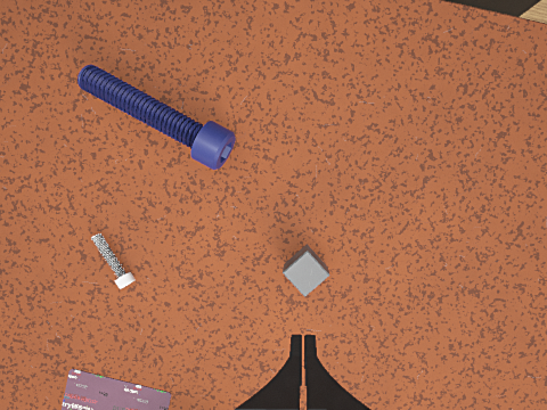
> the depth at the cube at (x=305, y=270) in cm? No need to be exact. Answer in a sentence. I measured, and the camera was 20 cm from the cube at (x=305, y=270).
The depth is 20 cm.
